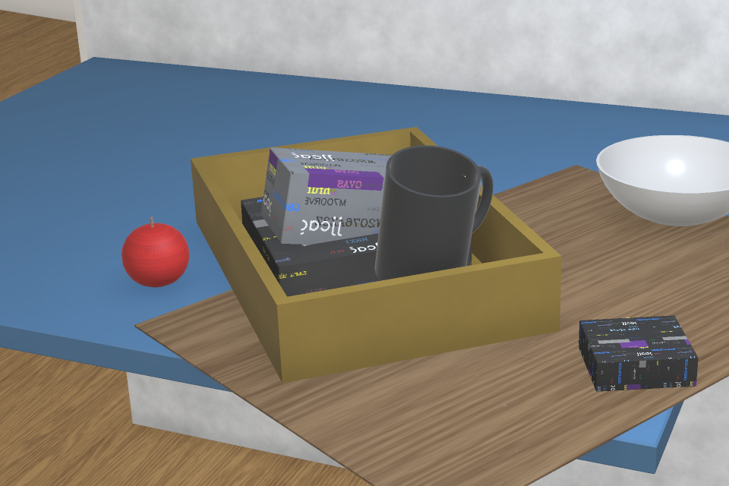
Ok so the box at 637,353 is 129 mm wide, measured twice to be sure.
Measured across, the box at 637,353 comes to 129 mm.
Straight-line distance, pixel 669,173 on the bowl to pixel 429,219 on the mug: 648 mm.
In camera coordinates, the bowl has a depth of 2084 mm.
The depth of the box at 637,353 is 1539 mm.
